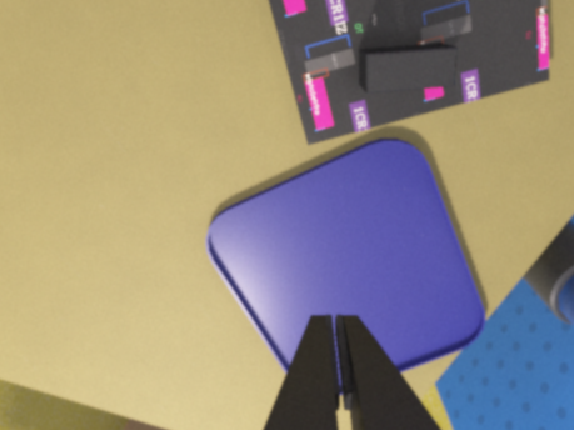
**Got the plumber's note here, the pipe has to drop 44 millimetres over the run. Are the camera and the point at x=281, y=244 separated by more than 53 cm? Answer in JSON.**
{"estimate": false}

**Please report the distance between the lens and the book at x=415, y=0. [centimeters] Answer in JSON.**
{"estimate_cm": 34.7}

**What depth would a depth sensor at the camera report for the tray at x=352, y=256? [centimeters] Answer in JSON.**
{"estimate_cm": 46.8}

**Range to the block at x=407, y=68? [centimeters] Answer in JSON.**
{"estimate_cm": 33.3}

